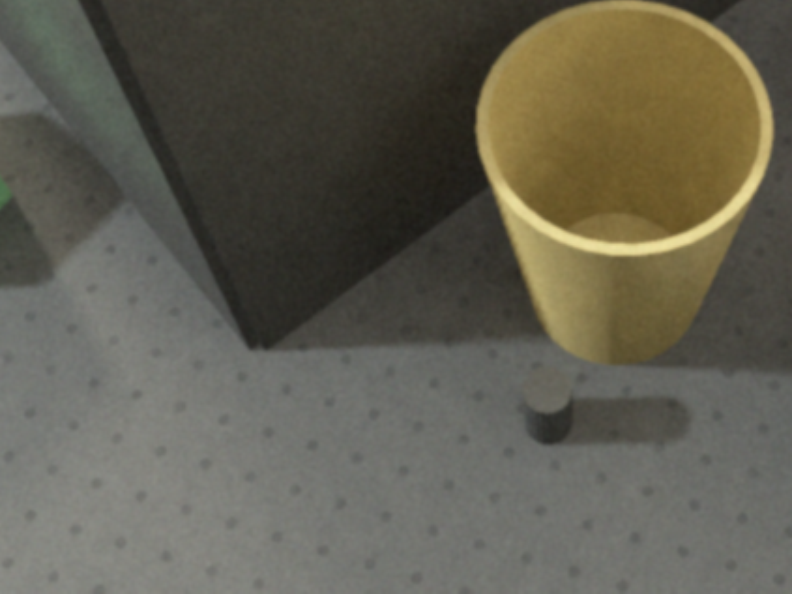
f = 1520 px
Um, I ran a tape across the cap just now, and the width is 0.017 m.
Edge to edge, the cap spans 0.017 m.
